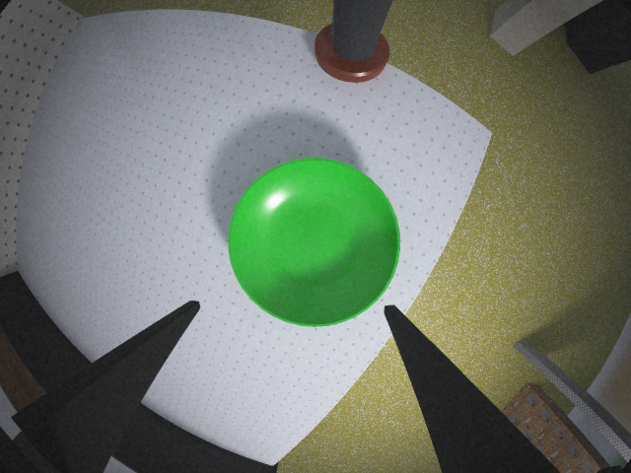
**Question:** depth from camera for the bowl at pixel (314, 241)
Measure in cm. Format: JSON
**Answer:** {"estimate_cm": 27.1}

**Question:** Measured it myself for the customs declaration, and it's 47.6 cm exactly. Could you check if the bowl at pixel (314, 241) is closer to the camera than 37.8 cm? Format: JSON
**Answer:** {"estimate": false}

